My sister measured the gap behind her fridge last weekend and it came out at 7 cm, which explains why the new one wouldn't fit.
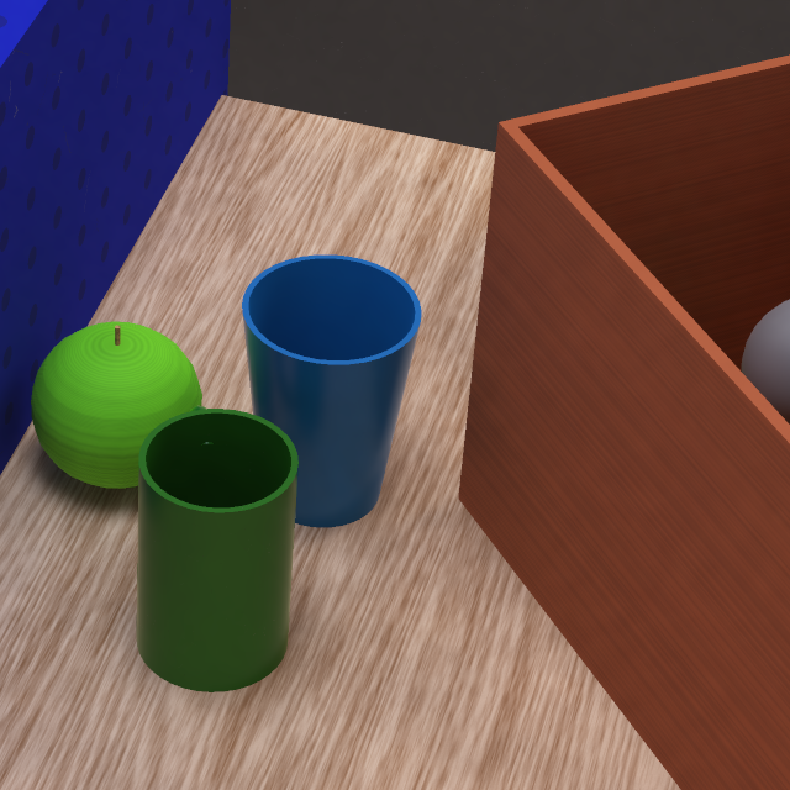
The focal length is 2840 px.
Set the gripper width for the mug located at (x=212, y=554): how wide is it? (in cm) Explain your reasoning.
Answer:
Distance ≈ 123.5 cm
Edges: (137, 548), (293, 550)
Size in pixels = √((293 − 137)² + (550 − 548)²) = 156 px
Actual size = distance × size in pixels / focal length = 123.5 × 156 / 2840 = 6.8 cm
